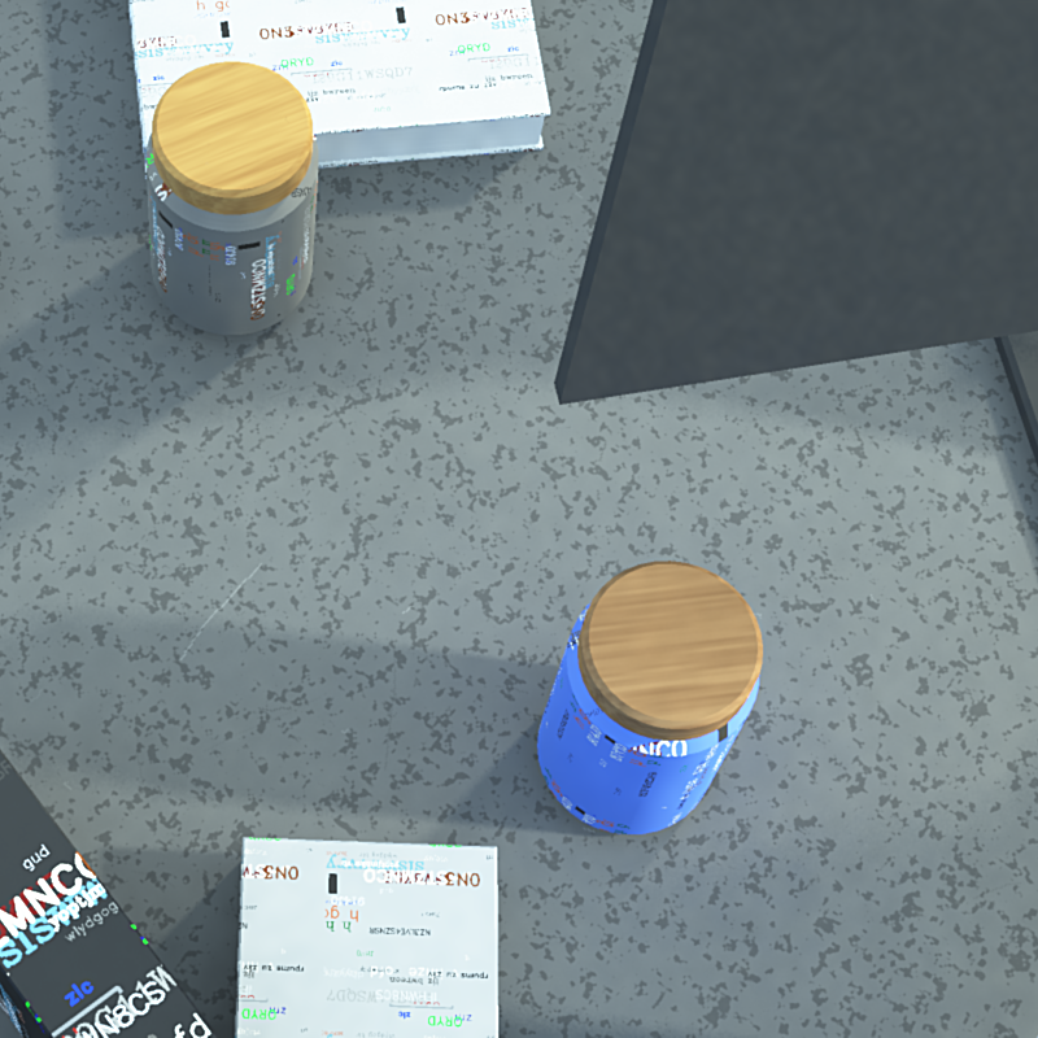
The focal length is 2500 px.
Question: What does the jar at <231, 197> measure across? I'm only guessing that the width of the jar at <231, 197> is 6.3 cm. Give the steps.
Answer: Distance from the camera ≈ 87.6 cm
Edges: (148, 197), (315, 197)
Size in pixels = 315 − 148 = 167 px
Actual size = distance from the camera × size in pixels ÷ focal length = 87.6 × 167 ÷ 2500 = 5.9 cm
